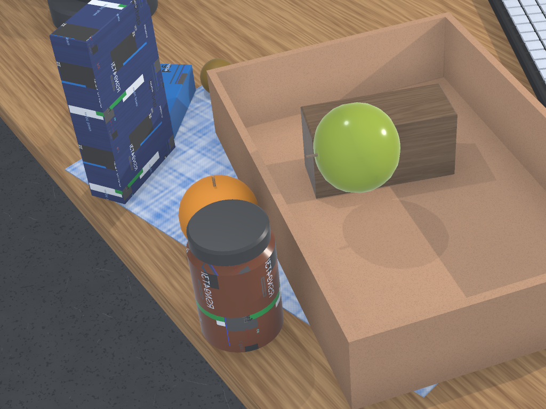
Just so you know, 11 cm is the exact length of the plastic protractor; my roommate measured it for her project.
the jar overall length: 12 cm.
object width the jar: 6 cm.
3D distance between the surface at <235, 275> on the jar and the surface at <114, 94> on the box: 24 cm.
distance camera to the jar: 69 cm.
